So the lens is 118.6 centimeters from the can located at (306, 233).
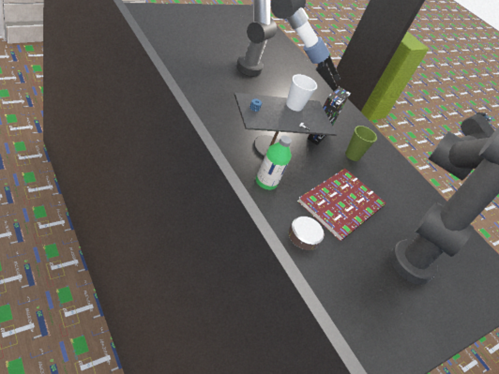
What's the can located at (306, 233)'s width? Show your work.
Depth = 118.6 cm (as stated)
Edge pixels: (292, 224), (319, 242)
Size in pixels = √((319 - 292)² + (242 - 224)²) = 32 px
Focal length ≈ 460 px
Actual size = depth · size in pixels / focal length = 118.6 · 32 / 460 = 8.3 cm
